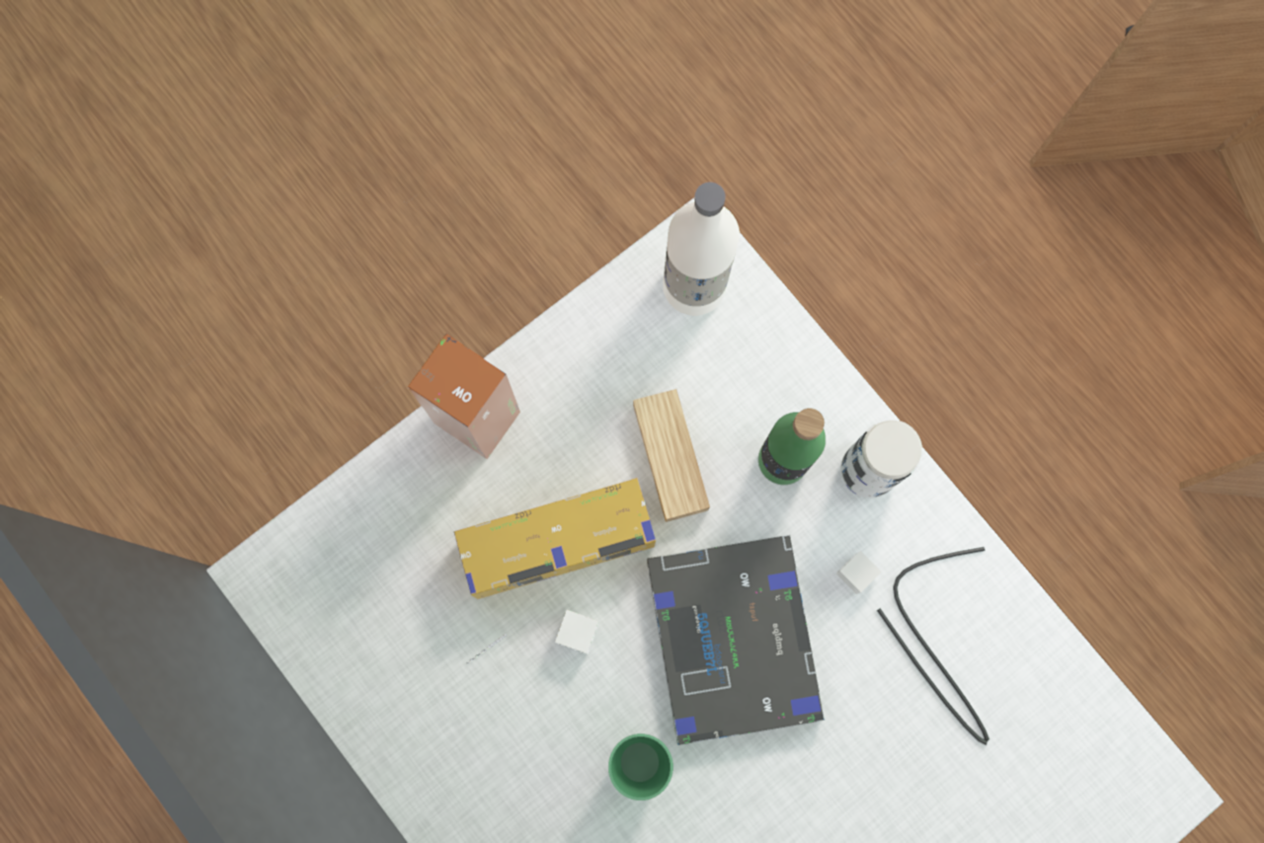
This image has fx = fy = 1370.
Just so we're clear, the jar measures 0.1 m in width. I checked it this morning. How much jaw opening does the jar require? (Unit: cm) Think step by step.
True span: about 10.0 cm, as given
No estimate is needed, so the answer is 10.0 cm.
